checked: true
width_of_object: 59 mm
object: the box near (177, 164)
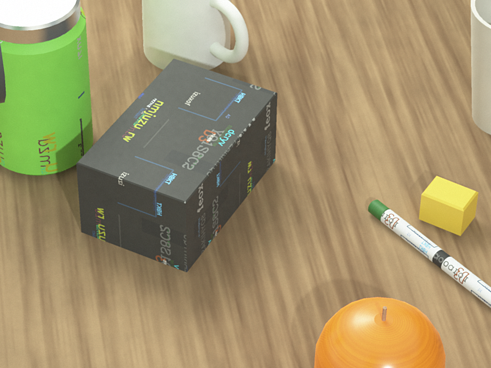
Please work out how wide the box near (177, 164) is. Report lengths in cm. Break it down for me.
Real size = 5.9 cm (your figure)
So the width is 5.9 cm.
